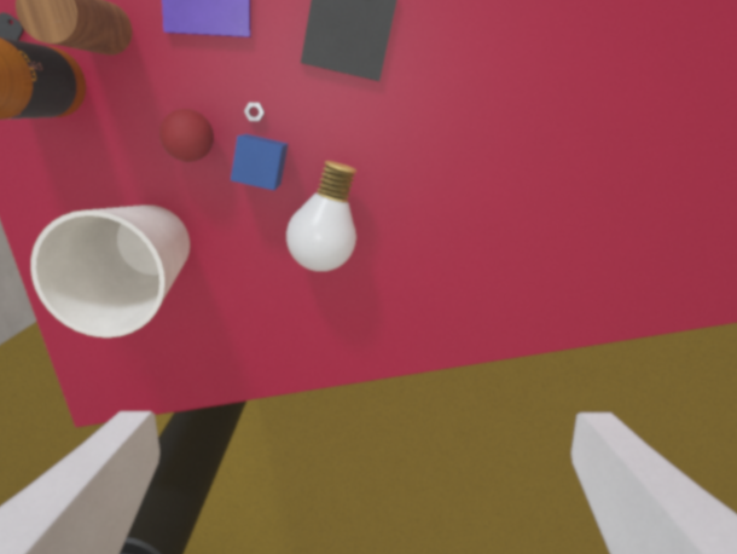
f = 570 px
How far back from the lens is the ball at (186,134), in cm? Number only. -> 41.6
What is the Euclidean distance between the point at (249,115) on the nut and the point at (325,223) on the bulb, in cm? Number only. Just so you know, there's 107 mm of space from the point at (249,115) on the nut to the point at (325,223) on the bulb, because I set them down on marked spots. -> 10.7
